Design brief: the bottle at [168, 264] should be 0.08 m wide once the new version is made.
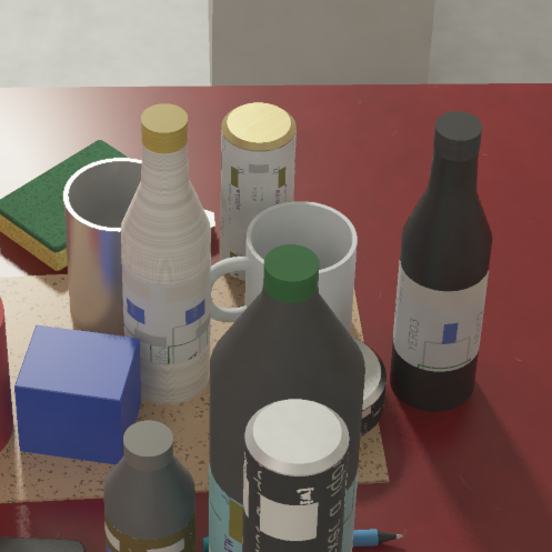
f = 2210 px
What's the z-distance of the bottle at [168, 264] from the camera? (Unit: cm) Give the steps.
Actual span ≈ 5.9 cm
Edge pixels: (121, 253), (210, 253)
Span in the image = 210 - 121 = 89 px
Depth = focal length * actual span / span in the image = 2210 * 5.9 / 89 = 146.5 cm
